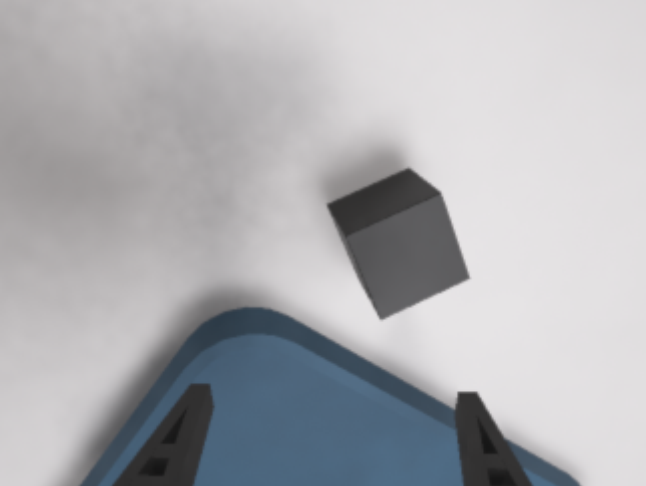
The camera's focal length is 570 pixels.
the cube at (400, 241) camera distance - 172 millimetres
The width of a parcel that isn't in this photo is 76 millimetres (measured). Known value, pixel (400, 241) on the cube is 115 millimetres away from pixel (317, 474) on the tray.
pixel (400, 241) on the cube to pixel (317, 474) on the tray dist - 115 millimetres
